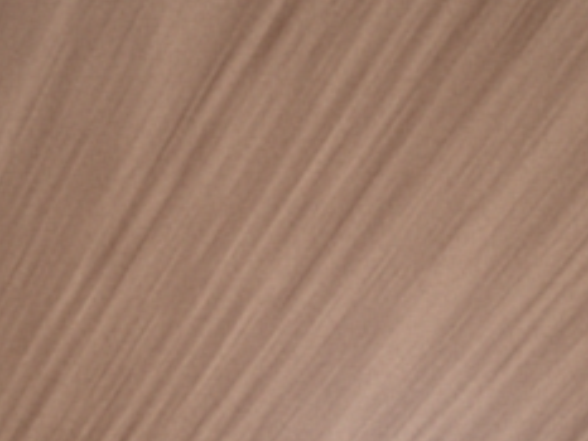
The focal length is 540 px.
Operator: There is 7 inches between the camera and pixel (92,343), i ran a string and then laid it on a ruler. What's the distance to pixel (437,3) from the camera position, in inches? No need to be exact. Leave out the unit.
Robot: 6
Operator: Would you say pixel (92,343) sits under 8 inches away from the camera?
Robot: Yes.
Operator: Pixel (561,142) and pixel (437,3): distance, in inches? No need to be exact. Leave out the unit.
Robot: 2
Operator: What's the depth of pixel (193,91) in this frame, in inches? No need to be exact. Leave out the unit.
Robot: 6
